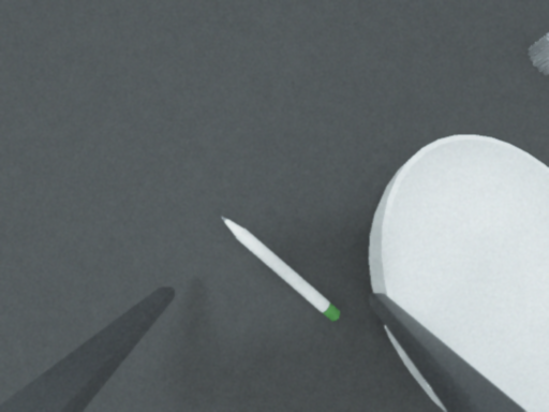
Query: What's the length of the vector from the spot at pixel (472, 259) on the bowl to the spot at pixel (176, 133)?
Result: approximately 221 millimeters
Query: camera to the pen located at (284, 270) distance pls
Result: approximately 145 millimeters
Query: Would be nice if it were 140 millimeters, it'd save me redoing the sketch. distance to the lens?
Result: approximately 145 millimeters
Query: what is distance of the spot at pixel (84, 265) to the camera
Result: approximately 130 millimeters
